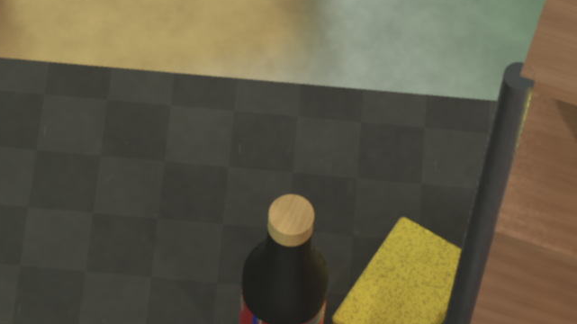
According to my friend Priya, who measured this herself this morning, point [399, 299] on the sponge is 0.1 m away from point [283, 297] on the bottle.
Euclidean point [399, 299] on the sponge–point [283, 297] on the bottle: 0.1 m
